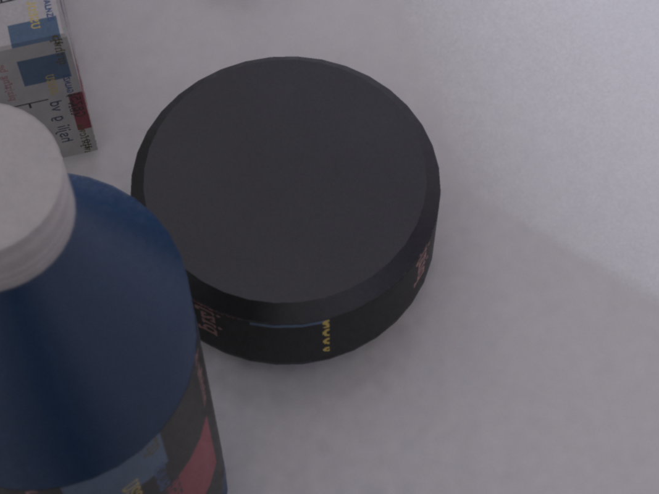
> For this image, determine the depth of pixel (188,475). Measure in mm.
317 mm
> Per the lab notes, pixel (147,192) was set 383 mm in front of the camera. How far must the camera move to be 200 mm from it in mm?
183 mm
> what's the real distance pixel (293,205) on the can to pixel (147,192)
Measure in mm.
39 mm
